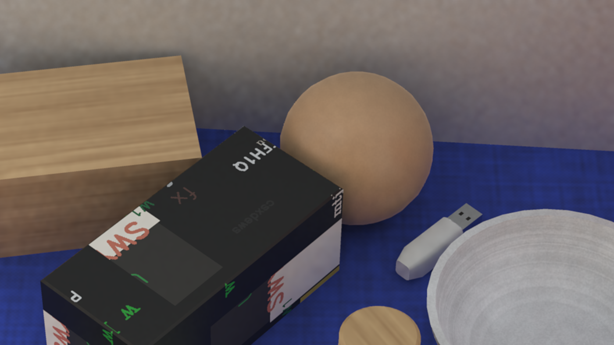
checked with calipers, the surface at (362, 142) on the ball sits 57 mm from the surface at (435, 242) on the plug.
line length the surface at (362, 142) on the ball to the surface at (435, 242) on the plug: 57 mm
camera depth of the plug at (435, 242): 861 mm
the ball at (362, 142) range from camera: 838 mm
